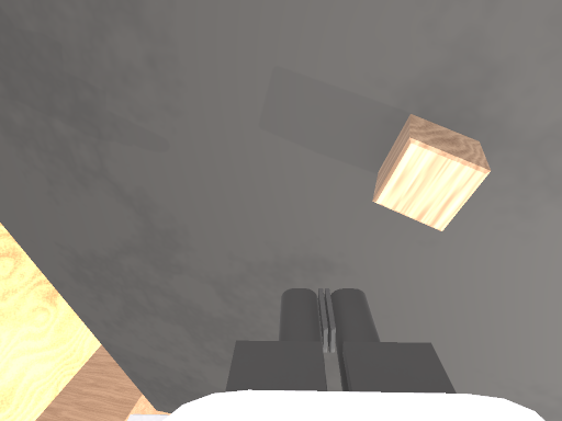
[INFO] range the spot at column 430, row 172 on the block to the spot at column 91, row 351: 0.588 metres
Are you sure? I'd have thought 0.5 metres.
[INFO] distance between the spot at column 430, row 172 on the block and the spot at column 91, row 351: 0.588 metres
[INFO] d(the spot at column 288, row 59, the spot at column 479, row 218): 0.101 metres
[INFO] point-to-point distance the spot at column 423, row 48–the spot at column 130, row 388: 1.564 metres
